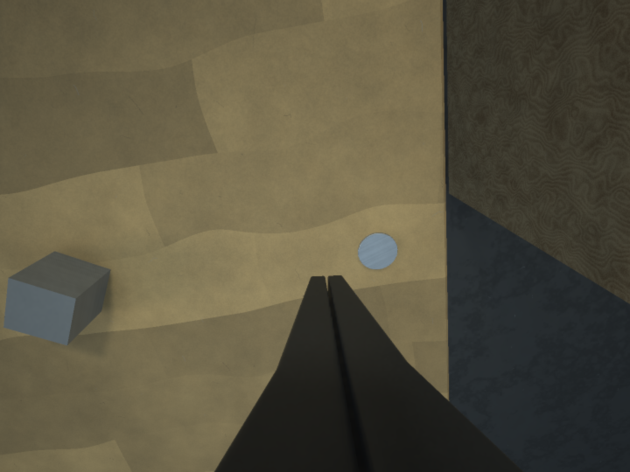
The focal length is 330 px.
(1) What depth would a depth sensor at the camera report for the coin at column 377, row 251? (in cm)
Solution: 20.1
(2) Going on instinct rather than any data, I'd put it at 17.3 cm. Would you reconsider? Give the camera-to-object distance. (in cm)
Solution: 20.1
